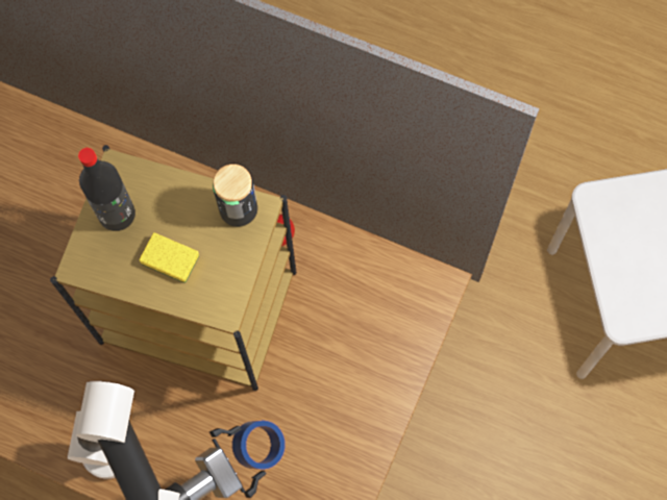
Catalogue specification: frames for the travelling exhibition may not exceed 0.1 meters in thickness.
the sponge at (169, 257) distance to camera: 2.42 meters
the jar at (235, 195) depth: 2.33 meters
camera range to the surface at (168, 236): 2.46 meters
